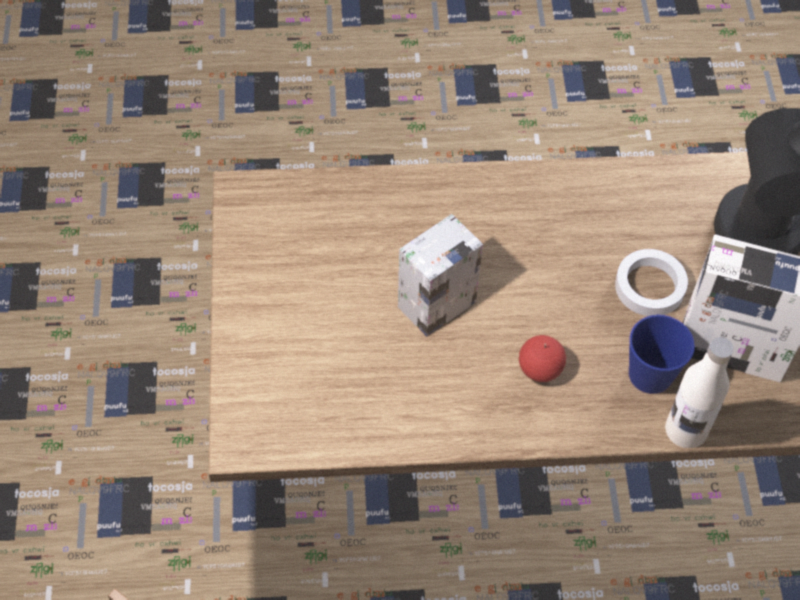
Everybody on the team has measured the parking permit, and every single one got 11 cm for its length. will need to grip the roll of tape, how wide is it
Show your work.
Distance ≈ 205.5 cm
Edge pixels: (618, 272), (684, 293)
Apparent span = √((684 − 618)² + (293 − 272)²) = 69 px
Focal length ≈ 1390 px
Actual span = distance × apparent span / focal length = 205.5 × 69 / 1390 = 10.2 cm
